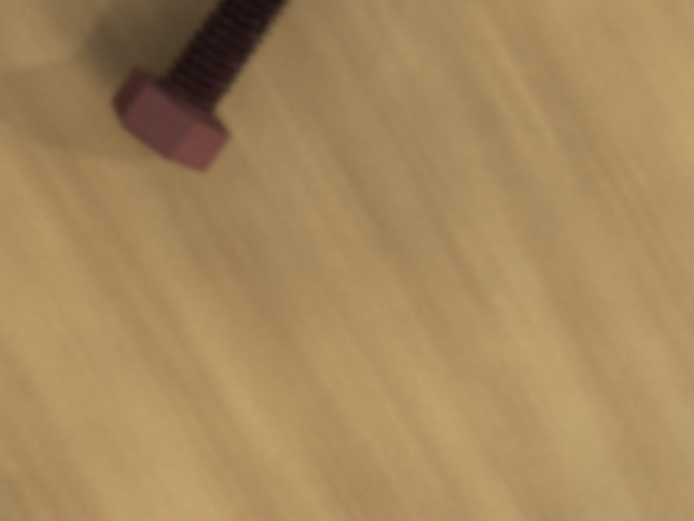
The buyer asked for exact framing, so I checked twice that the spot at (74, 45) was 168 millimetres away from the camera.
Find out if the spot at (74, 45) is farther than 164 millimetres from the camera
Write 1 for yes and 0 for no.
1
